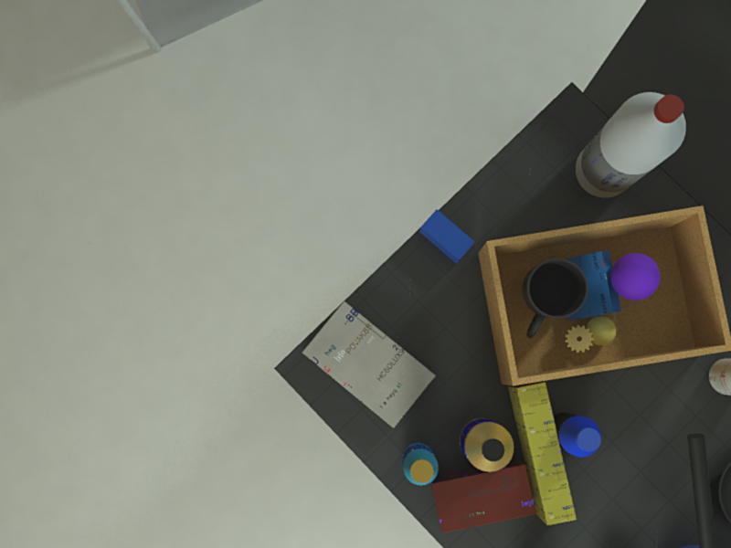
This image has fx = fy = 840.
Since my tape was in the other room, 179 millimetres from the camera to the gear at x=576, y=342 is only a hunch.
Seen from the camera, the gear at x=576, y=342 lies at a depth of 1218 millimetres.
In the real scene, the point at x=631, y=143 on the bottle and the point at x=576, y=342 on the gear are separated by 315 millimetres, point to point.
